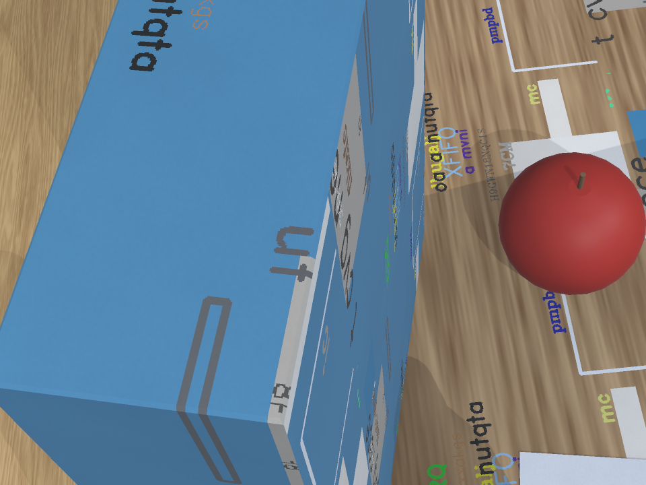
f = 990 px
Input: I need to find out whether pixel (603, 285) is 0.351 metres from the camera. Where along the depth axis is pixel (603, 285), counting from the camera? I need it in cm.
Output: approximately 46.8 centimetres
